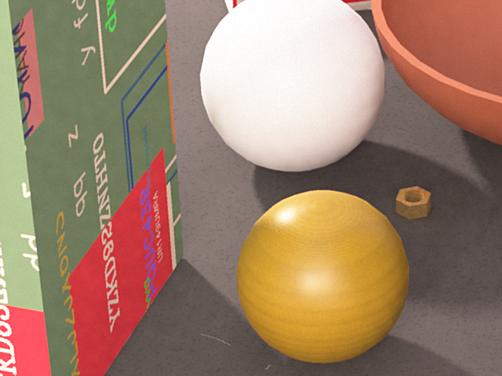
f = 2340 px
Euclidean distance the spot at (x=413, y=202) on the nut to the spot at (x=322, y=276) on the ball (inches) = 3.6
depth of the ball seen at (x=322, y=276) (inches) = 24.4
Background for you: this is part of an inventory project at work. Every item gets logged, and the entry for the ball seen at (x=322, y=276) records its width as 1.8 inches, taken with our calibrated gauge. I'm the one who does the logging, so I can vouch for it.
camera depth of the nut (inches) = 27.4
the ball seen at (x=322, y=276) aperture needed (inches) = 1.8
